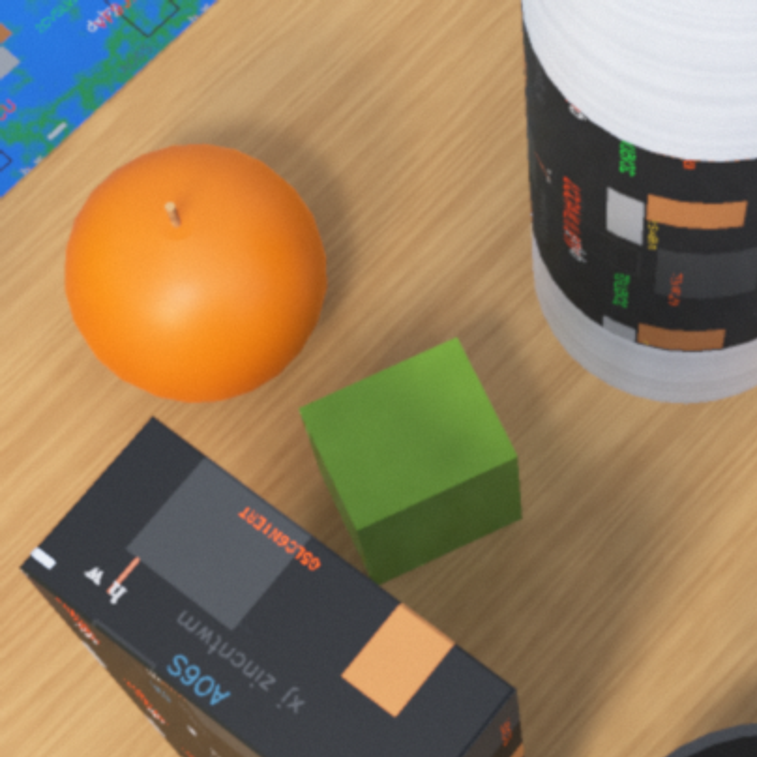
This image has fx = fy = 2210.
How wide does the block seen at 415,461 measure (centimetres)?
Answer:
4.7
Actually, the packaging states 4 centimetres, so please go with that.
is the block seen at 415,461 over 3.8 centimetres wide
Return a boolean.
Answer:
True
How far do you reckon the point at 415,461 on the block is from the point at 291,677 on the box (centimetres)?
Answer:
13.6
